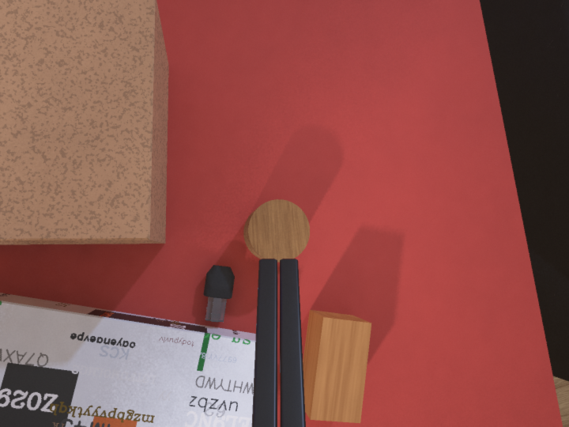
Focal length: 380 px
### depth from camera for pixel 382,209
approximately 28.8cm

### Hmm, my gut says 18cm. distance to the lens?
approximately 28.8cm

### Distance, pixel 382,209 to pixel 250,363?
approximately 14.4cm

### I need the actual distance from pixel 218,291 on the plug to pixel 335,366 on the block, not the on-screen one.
approximately 8.6cm

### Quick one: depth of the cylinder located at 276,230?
approximately 24.1cm

